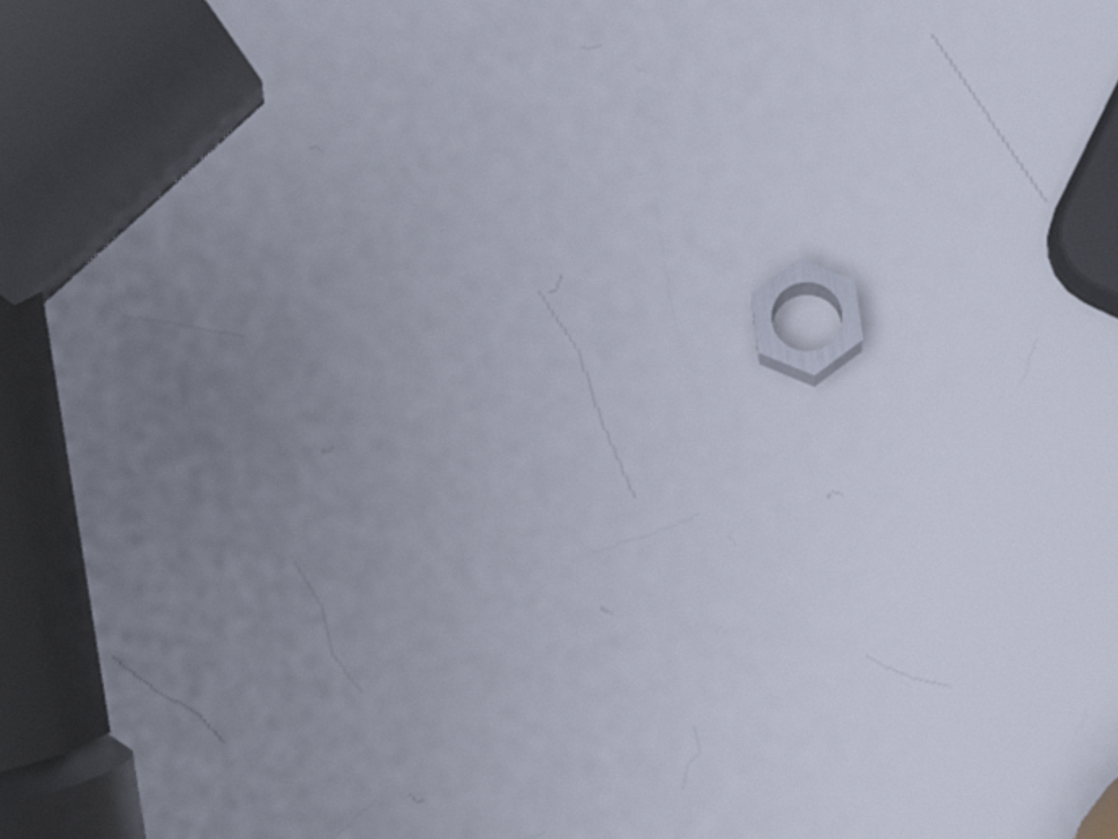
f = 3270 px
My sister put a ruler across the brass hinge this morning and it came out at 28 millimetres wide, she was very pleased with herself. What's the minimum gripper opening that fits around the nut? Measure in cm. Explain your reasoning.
Distance ≈ 49.7 cm
Edges: (754, 328), (859, 315)
Apparent size = √((859 − 754)² + (328 − 315)²) = 106 px
Actual size = distance × apparent size ÷ focal length = 49.7 × 106 ÷ 3270 = 1.6 cm
